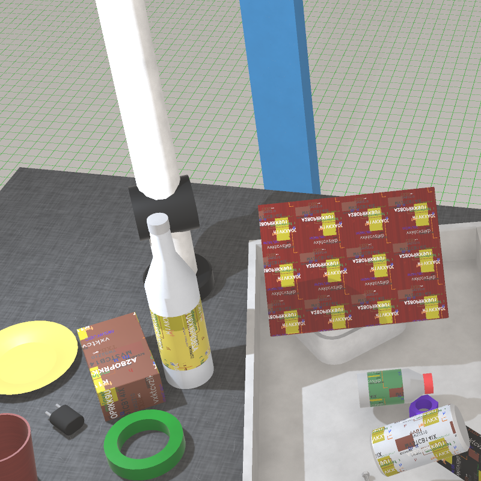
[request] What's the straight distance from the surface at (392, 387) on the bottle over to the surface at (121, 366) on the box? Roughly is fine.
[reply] 0.4 meters or so.
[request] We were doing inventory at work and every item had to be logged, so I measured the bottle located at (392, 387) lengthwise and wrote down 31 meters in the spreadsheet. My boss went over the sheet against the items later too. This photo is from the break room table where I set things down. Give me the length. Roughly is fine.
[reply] I think there's been a mix-up: it looks like 0.1 meters, not 31 meters.
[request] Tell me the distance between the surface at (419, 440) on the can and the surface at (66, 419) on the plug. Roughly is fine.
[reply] Around 0.5 meters, point to point.
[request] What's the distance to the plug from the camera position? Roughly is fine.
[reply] 1.6 meters from the camera.
